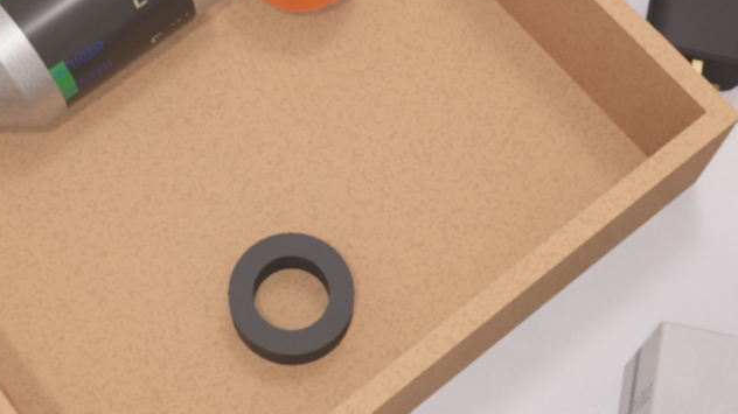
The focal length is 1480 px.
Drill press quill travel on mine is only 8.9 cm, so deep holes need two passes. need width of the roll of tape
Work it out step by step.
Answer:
Distance ≈ 61.4 cm
Edges: (228, 299), (354, 299)
Size in the image = 354 - 228 = 126 px
True size = distance × size in the image / focal length = 61.4 × 126 / 1480 = 5.2 cm
